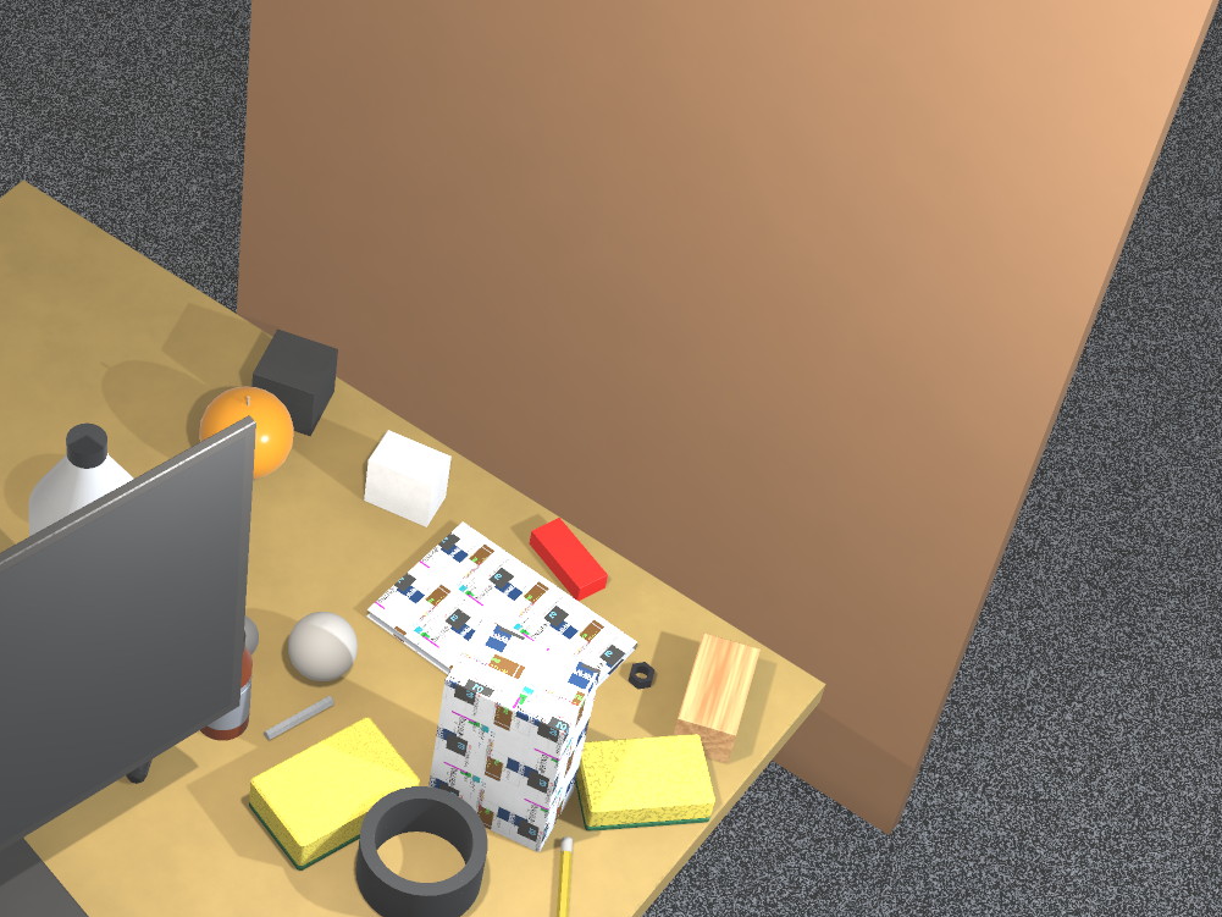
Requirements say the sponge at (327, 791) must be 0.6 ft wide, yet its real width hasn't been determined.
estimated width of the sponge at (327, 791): 0.3 ft
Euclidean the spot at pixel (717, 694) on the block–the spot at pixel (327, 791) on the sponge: 1.1 ft
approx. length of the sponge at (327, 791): 0.4 ft
